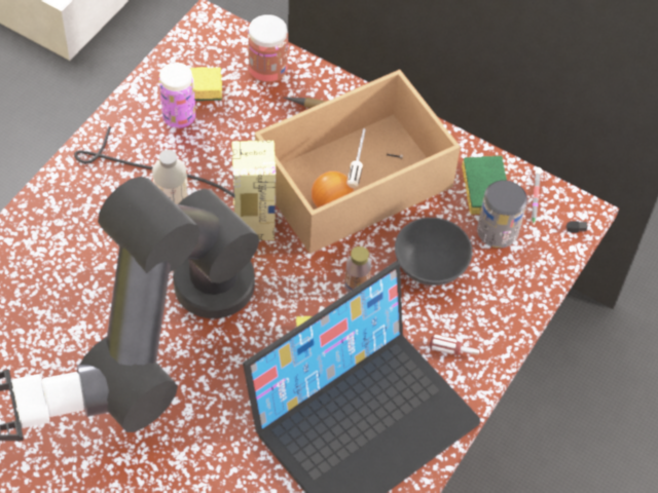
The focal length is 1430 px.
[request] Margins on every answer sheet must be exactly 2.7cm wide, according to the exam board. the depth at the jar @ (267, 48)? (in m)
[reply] 2.64 m.
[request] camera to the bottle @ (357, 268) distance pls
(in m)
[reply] 2.4 m.
